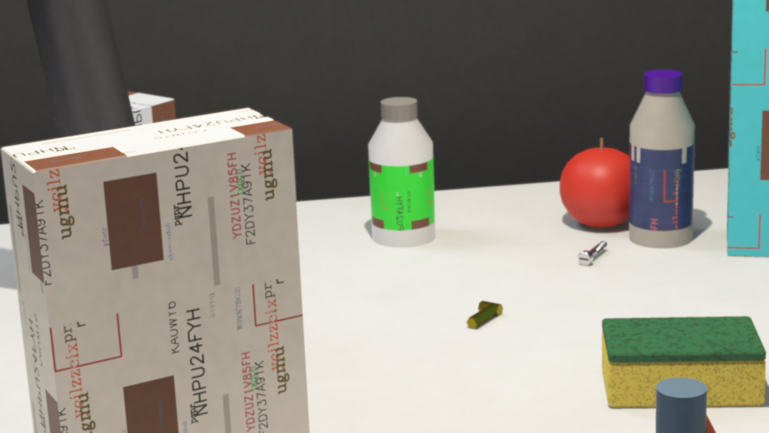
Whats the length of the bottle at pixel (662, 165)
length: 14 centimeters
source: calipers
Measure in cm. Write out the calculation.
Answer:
Actual size = 14.0 cm (as stated)
There's nothing to calculate: the length is 14.0 cm.
